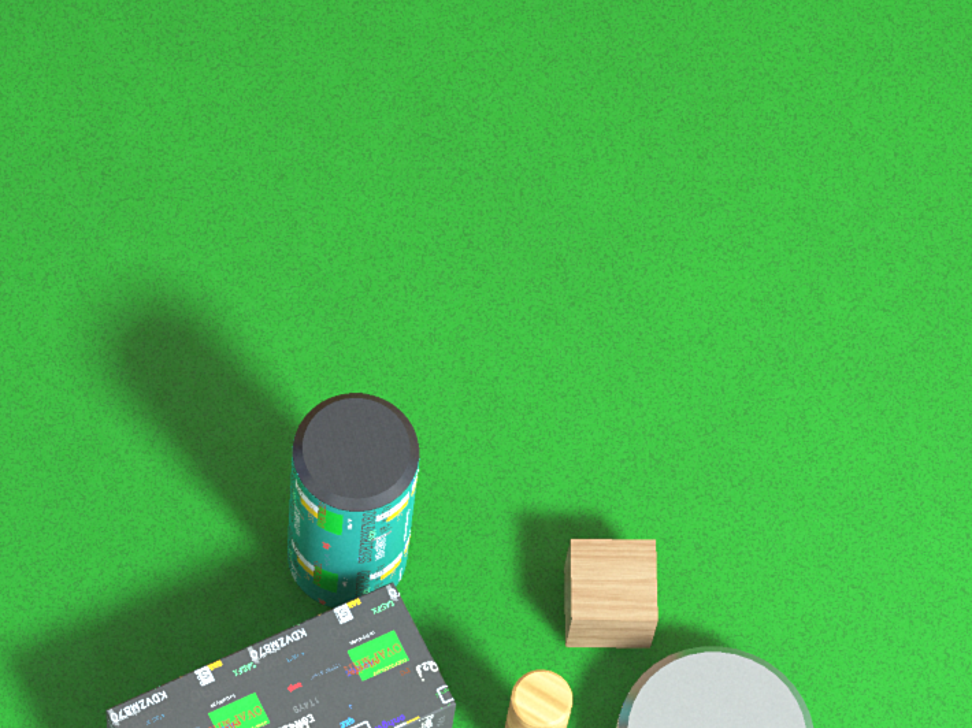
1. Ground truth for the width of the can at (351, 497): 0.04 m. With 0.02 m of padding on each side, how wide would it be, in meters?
0.08 m
